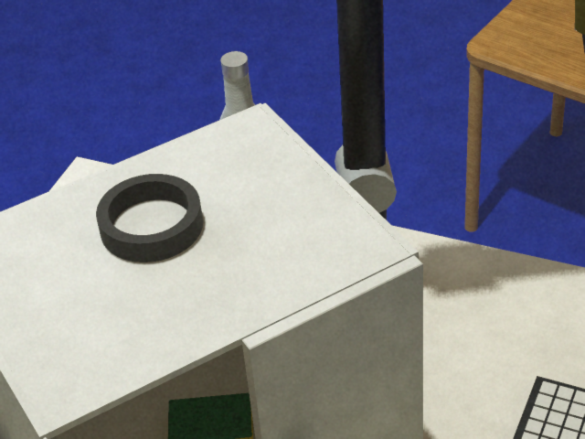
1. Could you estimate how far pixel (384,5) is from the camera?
~3.38 m
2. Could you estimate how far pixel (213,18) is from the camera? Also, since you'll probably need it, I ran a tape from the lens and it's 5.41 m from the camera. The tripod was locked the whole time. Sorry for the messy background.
5.41 m
